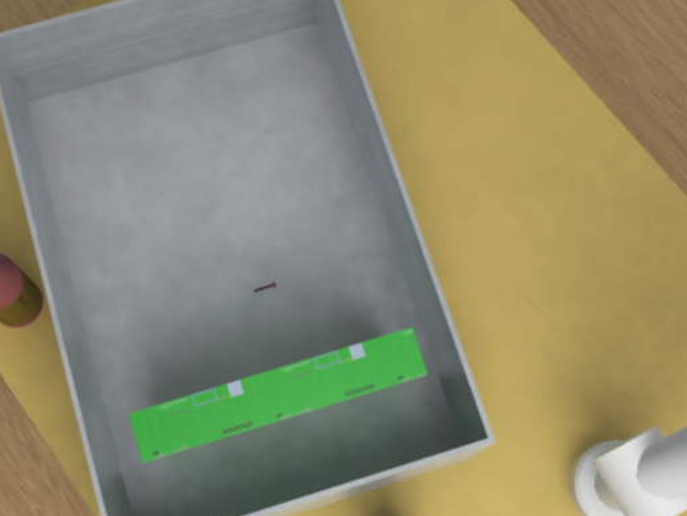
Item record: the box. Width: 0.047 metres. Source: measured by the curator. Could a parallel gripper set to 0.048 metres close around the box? yes
